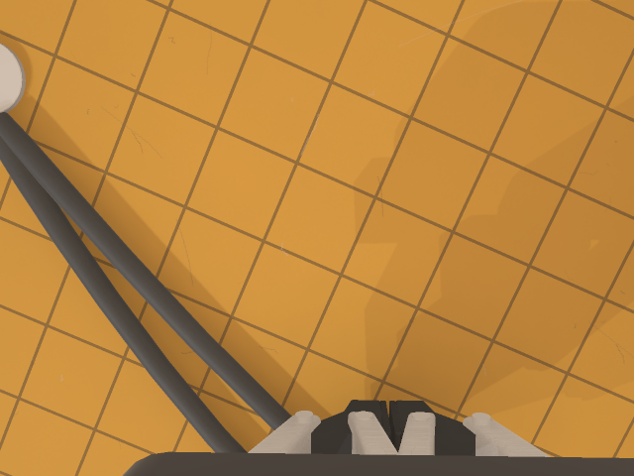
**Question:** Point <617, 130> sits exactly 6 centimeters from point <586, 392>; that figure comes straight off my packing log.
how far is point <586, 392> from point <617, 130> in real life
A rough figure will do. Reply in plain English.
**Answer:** The answer is 6 centimeters.

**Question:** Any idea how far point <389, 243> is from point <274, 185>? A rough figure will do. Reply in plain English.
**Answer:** 3 centimeters

